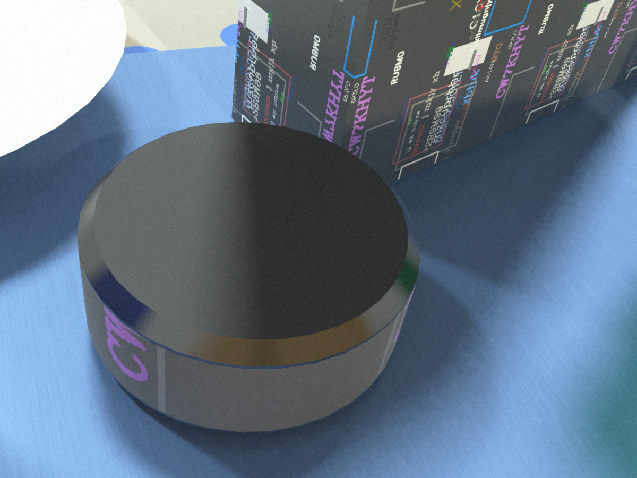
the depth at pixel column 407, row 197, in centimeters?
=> 25.2 centimetres
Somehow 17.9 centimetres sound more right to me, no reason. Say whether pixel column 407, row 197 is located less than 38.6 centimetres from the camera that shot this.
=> Yes
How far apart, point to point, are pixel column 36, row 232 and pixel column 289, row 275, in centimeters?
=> 8.9 centimetres
